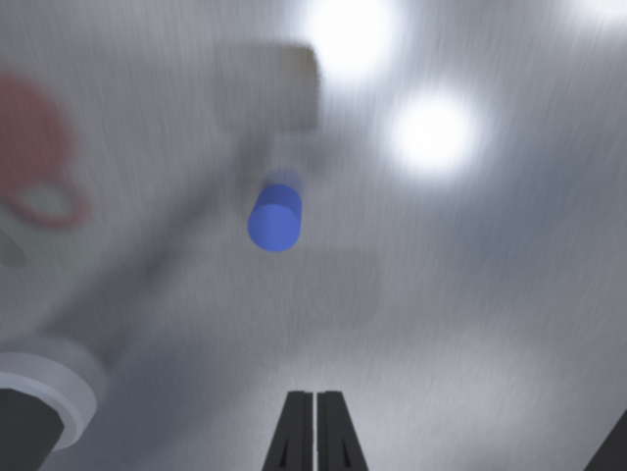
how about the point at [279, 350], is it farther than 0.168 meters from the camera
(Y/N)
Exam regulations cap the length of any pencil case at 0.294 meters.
Y
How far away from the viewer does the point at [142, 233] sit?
0.195 meters
